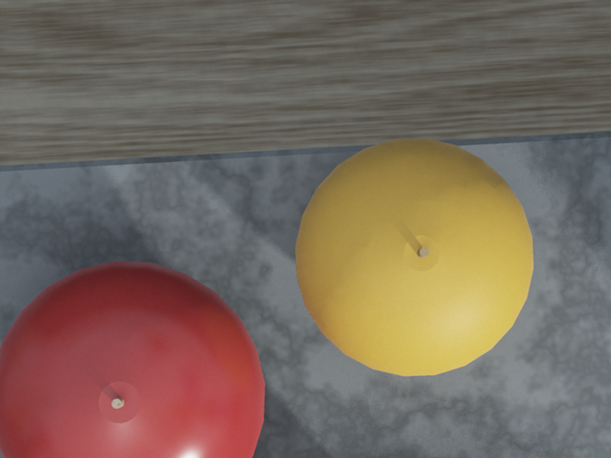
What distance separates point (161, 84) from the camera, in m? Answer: 1.241 m, roughly.
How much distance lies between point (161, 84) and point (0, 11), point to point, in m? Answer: It's about 0.107 m.
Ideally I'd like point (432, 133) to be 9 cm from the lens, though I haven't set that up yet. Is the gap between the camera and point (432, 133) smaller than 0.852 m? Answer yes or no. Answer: No.
